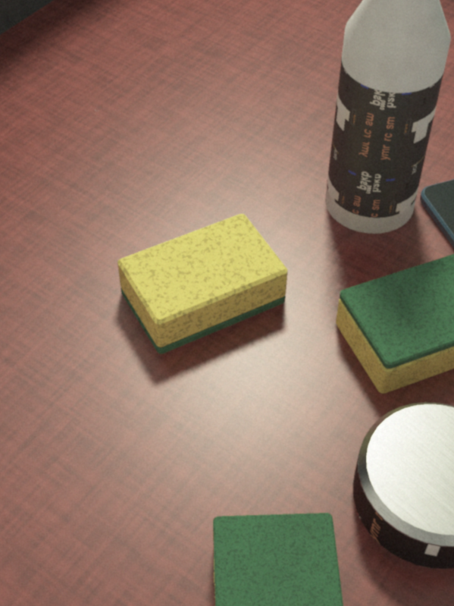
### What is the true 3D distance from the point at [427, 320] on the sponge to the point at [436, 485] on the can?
11 centimetres

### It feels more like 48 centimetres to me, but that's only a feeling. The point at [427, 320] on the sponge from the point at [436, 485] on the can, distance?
11 centimetres

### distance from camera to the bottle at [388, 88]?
55 centimetres

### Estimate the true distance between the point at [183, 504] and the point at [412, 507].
12 centimetres

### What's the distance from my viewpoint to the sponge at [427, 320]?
55 centimetres

